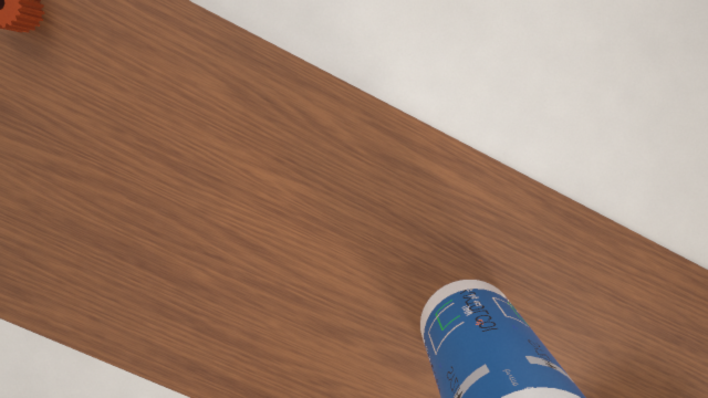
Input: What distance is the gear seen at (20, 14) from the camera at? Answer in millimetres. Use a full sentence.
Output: The depth at the gear seen at (20, 14) is 244 mm.
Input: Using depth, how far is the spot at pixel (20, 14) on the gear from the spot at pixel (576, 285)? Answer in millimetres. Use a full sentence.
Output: Measured in 3D, the distance from the spot at pixel (20, 14) on the gear to the spot at pixel (576, 285) is 366 mm.
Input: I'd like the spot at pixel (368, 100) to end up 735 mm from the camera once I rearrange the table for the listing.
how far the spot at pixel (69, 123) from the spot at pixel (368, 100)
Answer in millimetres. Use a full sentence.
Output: The segment joining the spot at pixel (69, 123) and the spot at pixel (368, 100) has a length of 181 mm.
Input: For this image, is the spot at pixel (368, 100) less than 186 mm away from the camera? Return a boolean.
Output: false
